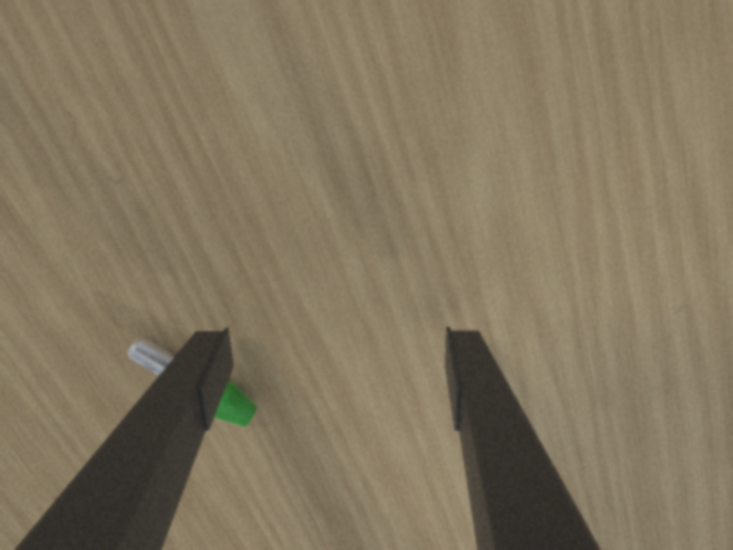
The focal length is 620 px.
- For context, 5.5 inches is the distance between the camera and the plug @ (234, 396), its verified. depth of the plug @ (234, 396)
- 5.5 inches.
